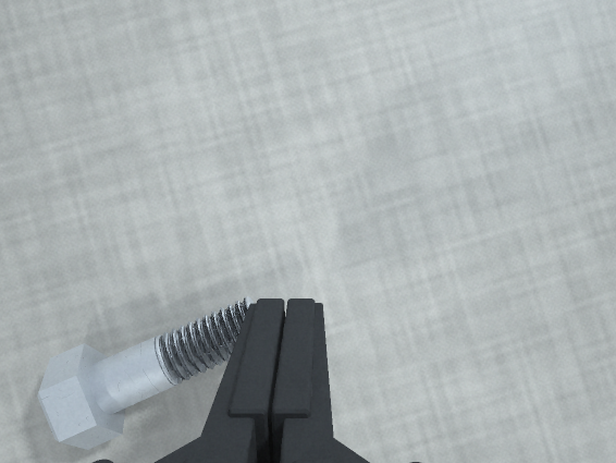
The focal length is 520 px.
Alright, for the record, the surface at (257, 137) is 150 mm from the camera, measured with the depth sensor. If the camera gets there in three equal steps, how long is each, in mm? 50 mm
